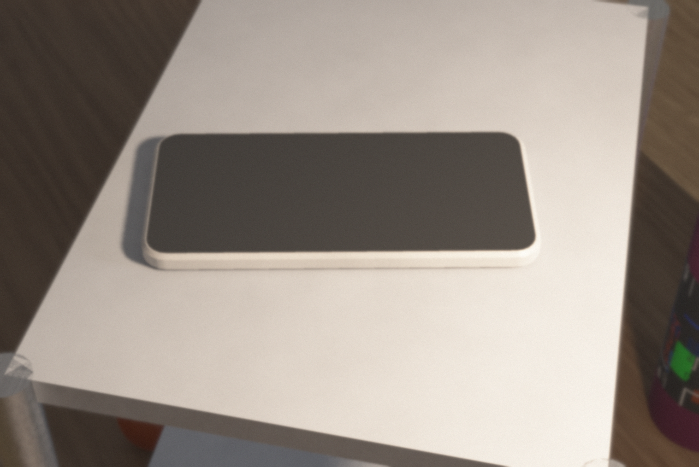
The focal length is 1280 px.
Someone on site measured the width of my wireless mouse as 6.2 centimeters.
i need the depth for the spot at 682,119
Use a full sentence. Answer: The camera sees the spot at 682,119 at a depth of 239.9 centimeters.
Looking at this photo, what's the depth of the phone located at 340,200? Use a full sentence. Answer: Along the camera's viewing axis, the phone located at 340,200 is 49.8 centimeters out.
